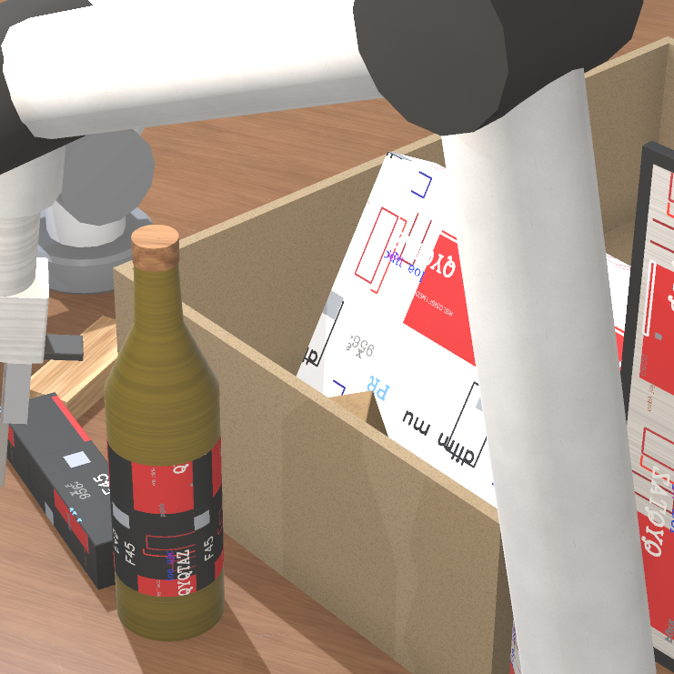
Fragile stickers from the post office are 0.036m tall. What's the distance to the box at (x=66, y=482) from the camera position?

Depth: 1.61m.

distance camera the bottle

It's 1.44m away.

